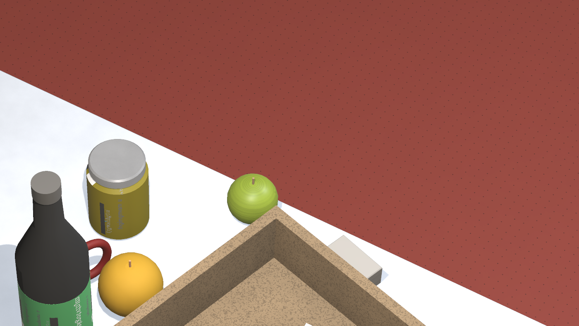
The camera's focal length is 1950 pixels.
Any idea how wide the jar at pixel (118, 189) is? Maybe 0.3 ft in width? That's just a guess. 0.2 ft
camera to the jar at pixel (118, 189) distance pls 7.2 ft
